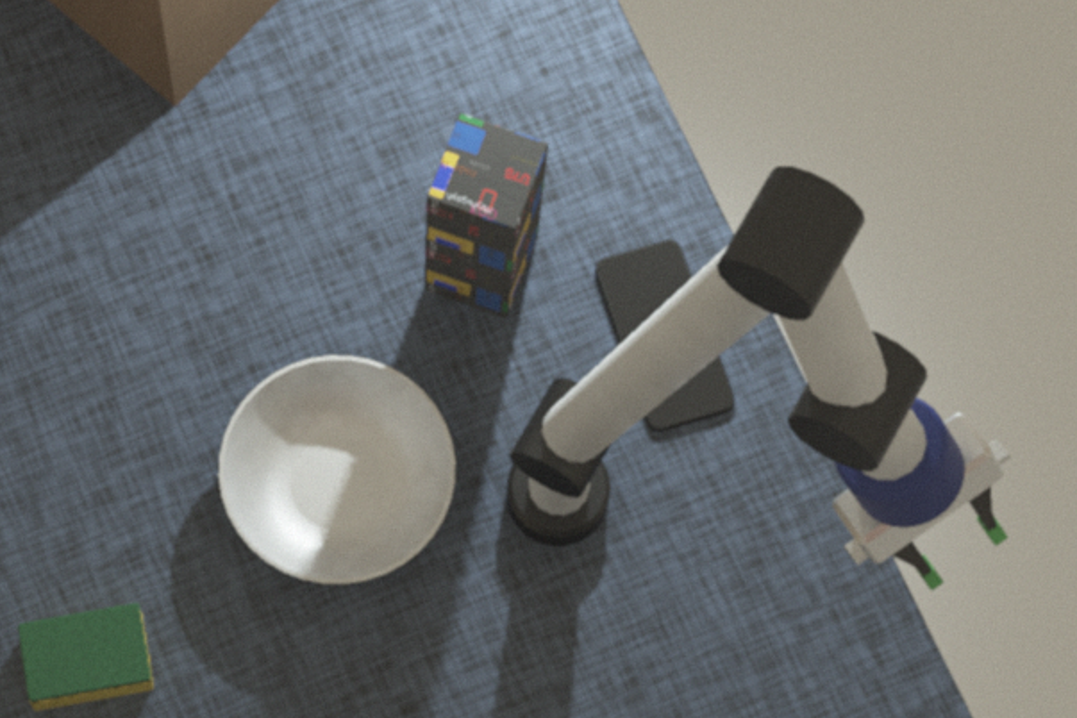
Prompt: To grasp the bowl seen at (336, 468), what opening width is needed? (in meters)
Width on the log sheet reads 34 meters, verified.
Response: About 0.18 meters, going by the photo. Is 34 meters a typo?

